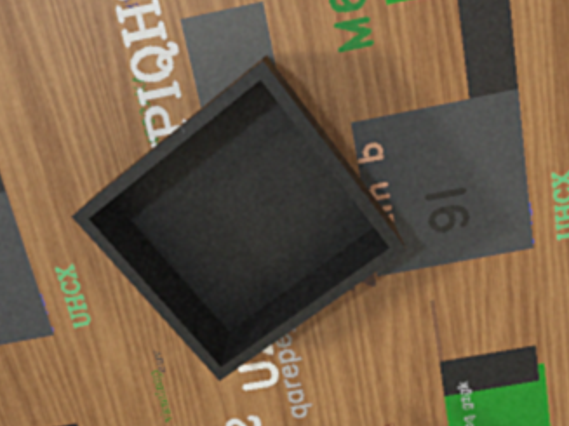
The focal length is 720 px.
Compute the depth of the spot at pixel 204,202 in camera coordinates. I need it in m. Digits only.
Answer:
0.306
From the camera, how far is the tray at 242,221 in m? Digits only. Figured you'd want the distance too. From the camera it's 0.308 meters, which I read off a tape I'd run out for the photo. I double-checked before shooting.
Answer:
0.308
